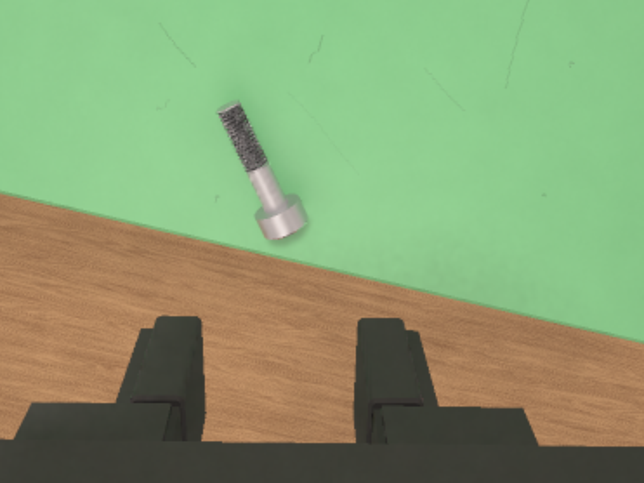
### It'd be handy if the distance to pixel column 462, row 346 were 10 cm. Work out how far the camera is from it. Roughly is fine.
Roughly 129 cm.

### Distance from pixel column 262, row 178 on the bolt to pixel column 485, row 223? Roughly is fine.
Roughly 7 cm.

